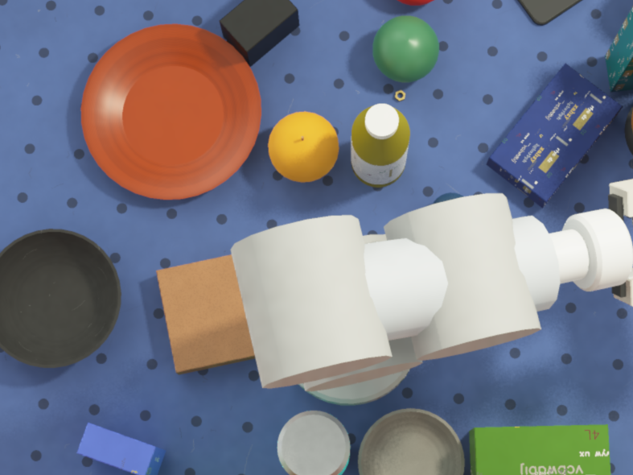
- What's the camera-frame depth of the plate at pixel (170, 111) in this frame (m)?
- about 1.64 meters
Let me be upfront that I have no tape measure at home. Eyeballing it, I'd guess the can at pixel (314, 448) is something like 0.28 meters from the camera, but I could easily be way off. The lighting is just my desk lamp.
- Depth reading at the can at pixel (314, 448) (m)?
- about 1.46 meters
